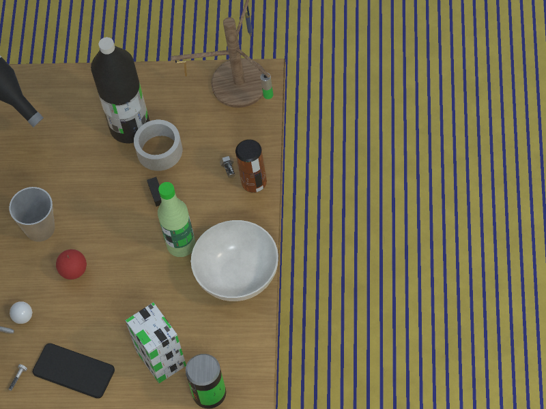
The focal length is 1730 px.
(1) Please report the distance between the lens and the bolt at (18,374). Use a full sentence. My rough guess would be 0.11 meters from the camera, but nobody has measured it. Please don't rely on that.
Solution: Measured from the camera, the bolt at (18,374) is 3.43 meters away.
